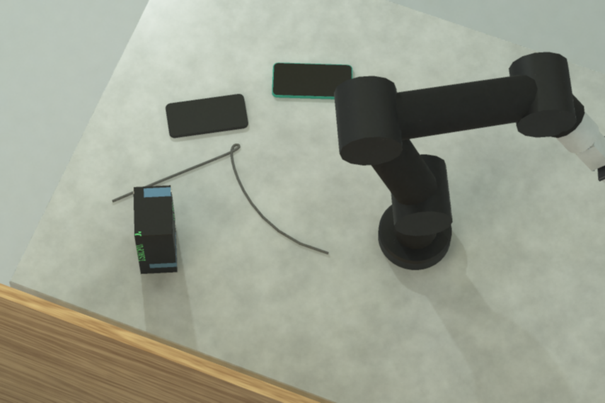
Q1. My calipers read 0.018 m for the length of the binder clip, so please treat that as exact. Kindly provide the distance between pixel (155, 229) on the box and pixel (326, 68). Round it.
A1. 0.5 m.

